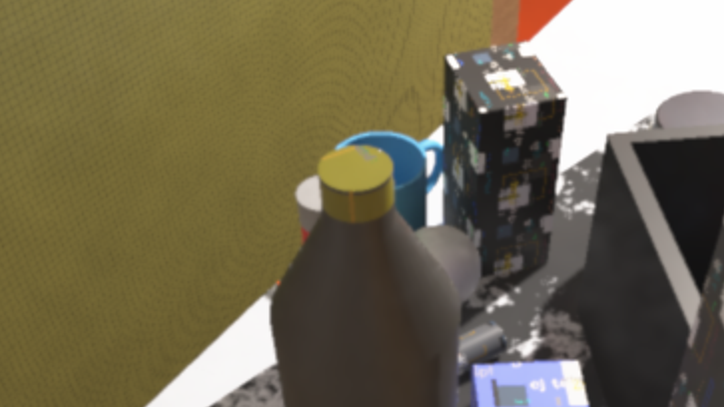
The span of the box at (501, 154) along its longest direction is 18 cm.
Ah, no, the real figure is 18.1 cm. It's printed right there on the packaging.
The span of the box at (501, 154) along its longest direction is 18.1 cm.
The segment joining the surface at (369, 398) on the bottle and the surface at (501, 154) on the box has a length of 33.7 cm.
